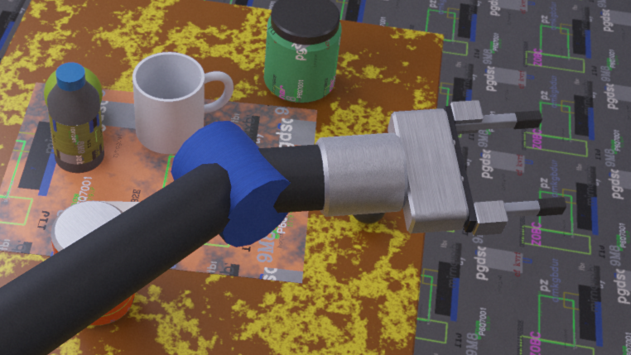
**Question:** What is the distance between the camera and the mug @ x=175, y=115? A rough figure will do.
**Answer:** 47 inches

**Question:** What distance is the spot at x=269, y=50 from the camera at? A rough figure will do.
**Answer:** 50 inches

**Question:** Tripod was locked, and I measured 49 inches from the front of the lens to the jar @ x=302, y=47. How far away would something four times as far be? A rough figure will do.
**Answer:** 196 inches

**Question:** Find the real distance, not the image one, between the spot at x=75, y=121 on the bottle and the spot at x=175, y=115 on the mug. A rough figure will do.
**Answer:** 4 inches

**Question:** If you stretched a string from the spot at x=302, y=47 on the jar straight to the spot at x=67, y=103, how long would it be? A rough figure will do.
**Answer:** 11 inches

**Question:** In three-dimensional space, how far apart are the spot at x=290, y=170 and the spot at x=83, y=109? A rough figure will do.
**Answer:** 14 inches

